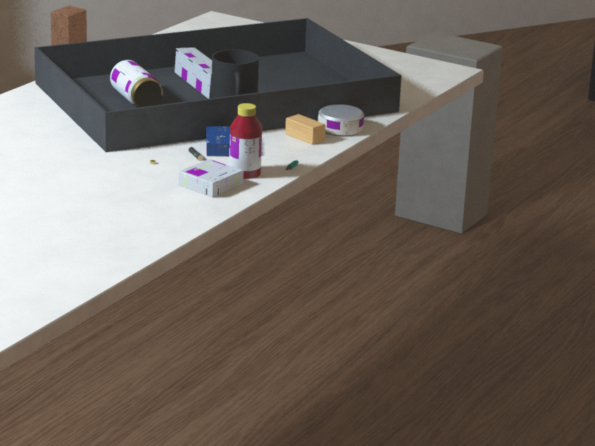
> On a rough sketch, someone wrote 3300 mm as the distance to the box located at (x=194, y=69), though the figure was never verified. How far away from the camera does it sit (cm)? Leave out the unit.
319
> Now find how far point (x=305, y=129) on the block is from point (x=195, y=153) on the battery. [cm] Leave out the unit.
22
